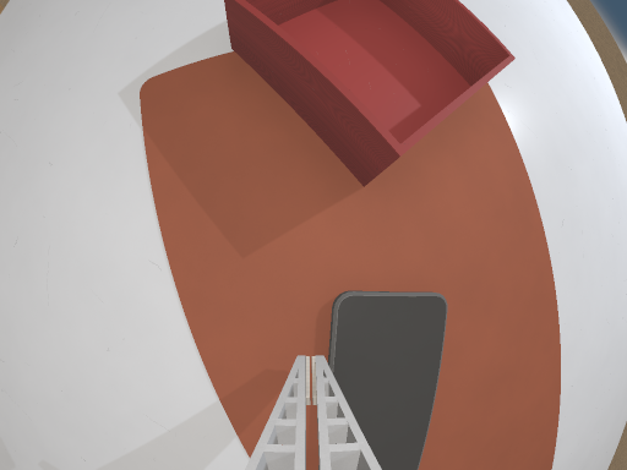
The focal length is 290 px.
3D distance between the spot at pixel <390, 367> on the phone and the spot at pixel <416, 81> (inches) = 7.3
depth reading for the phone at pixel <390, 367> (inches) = 5.7
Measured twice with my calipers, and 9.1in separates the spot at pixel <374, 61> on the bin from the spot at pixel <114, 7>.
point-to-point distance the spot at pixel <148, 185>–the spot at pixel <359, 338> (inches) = 5.7
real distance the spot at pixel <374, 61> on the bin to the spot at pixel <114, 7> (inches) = 9.1
